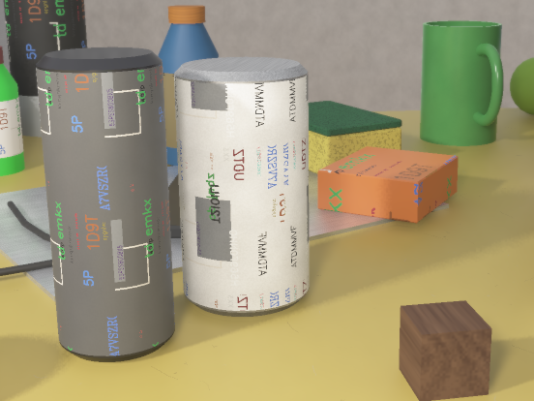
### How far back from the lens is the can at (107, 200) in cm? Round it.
36

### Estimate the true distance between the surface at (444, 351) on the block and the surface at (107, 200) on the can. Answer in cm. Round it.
15

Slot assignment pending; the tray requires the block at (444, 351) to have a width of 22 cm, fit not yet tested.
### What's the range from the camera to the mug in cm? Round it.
79

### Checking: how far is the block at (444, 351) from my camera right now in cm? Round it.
35

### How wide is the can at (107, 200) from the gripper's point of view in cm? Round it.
5

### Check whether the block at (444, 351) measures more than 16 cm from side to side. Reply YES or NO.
NO.

